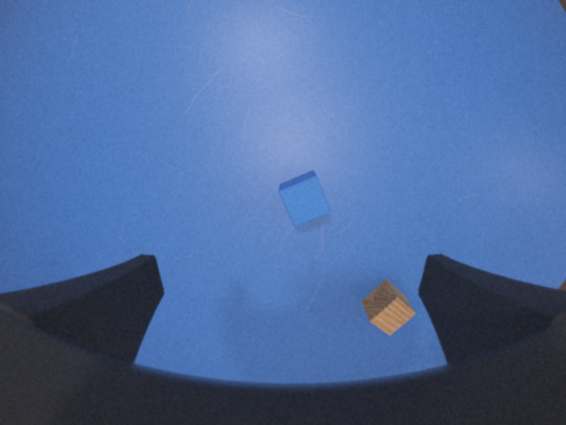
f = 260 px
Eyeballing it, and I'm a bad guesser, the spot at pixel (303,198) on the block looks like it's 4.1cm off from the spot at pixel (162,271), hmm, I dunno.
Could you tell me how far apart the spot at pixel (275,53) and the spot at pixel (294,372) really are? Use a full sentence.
Measured in 3D, the distance from the spot at pixel (275,53) to the spot at pixel (294,372) is 31.3cm.
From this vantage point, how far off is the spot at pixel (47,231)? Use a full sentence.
The z-distance from the camera to the spot at pixel (47,231) is 21.4cm.
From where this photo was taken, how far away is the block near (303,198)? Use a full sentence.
The camera is separated from the block near (303,198) by 16.8cm.
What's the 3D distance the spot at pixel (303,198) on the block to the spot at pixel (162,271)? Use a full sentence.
As the crow flies, the spot at pixel (303,198) on the block to the spot at pixel (162,271) is 15.1cm.
